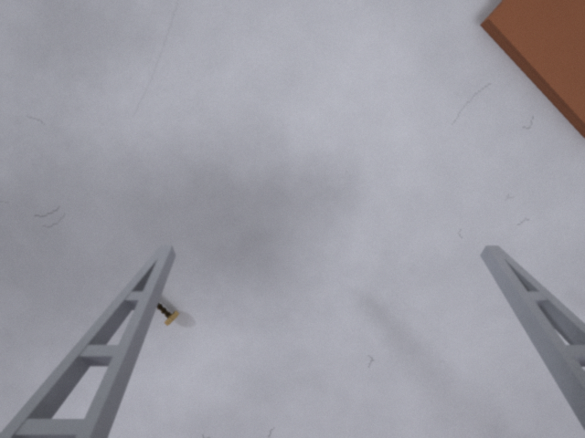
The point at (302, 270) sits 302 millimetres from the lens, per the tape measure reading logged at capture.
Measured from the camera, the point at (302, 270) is 302 millimetres away.
